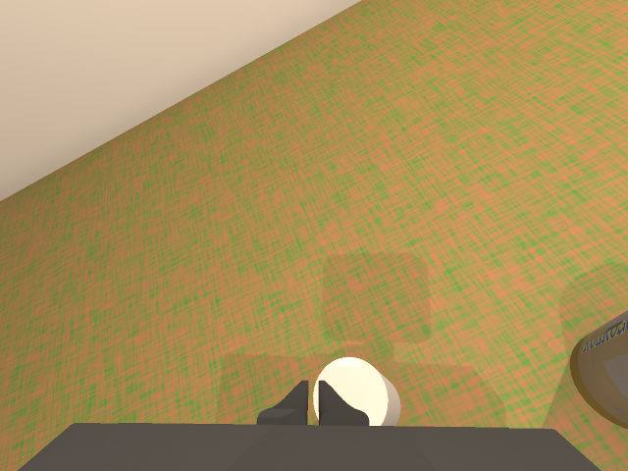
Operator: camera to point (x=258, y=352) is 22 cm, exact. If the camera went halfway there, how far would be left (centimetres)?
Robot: 11 cm
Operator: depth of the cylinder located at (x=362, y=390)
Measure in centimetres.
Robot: ~13.9 cm
